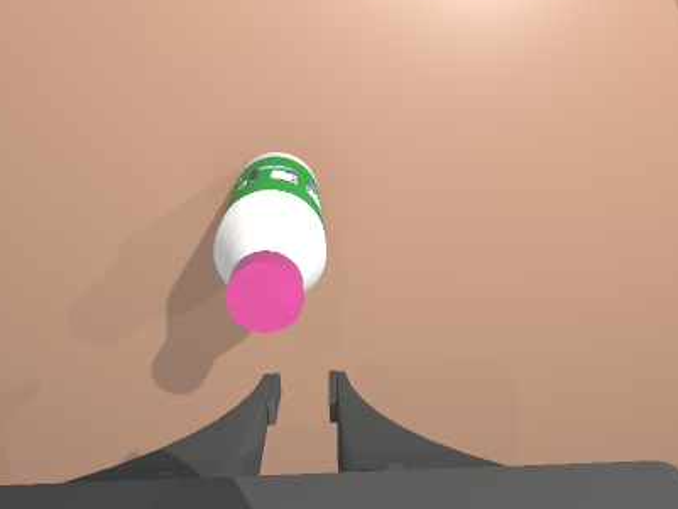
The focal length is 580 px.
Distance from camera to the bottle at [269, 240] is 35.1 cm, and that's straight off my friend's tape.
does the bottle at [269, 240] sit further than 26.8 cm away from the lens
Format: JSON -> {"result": true}
